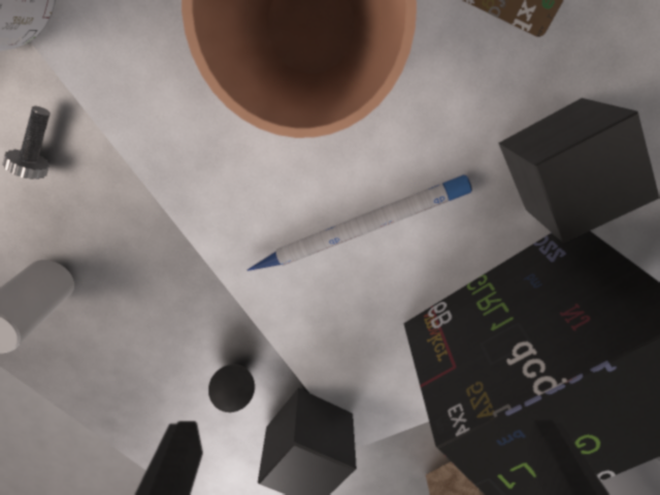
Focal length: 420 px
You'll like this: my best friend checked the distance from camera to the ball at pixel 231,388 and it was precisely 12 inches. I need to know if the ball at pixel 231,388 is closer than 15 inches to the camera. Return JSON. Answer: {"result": true}
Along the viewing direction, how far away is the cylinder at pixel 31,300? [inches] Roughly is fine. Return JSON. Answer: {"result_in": 10}
